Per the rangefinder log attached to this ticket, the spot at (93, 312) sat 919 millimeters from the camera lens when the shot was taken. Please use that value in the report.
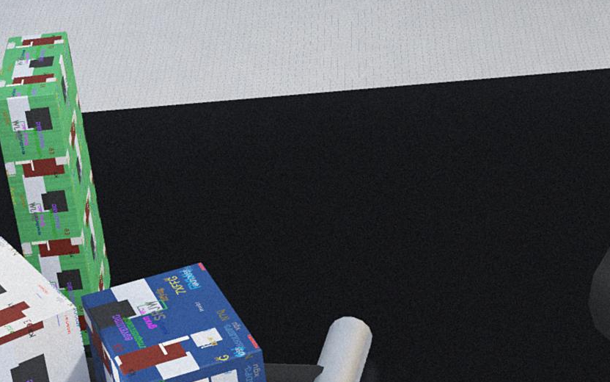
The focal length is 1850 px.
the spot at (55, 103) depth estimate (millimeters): 1086
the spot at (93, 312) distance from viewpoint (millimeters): 919
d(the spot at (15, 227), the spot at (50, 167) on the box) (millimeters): 229
